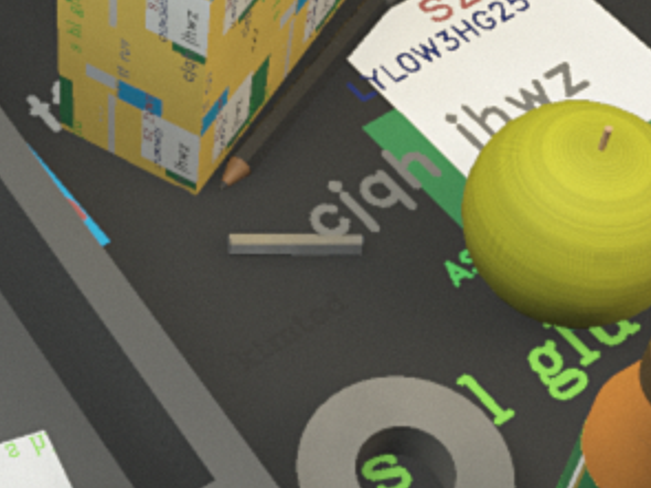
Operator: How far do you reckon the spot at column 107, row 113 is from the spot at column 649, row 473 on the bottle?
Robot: Roughly 244 mm
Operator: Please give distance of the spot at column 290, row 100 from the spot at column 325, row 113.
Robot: Roughly 18 mm
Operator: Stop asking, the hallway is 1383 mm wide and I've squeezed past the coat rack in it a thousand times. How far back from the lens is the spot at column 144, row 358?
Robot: Roughly 510 mm
